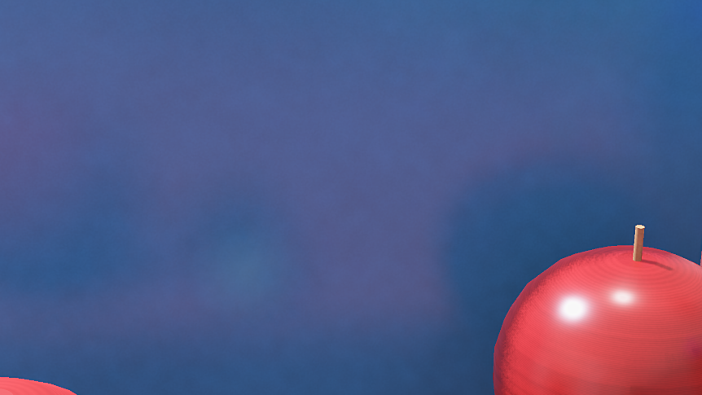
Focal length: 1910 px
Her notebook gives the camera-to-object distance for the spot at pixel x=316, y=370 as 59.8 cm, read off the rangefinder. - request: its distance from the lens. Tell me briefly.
The depth is 59.8 cm.
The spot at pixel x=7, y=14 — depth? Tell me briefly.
That's 54.6 cm.
